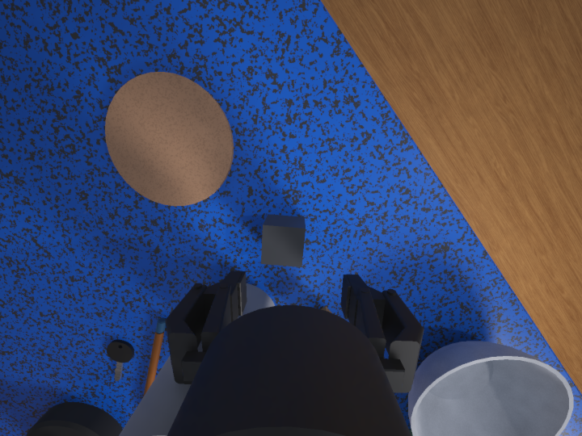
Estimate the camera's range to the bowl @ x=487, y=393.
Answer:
Approx. 8.3 in.
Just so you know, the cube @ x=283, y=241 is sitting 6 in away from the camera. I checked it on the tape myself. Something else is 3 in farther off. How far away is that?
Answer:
9 in.
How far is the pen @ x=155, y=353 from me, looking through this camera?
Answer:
Approx. 8.2 in.
